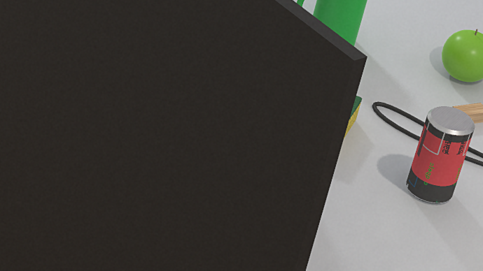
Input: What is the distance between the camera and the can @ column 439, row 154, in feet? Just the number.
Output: 8.5
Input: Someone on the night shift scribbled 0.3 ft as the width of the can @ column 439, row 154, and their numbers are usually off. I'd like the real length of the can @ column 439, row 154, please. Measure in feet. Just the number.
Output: 0.4
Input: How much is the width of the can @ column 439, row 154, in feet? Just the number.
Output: 0.2
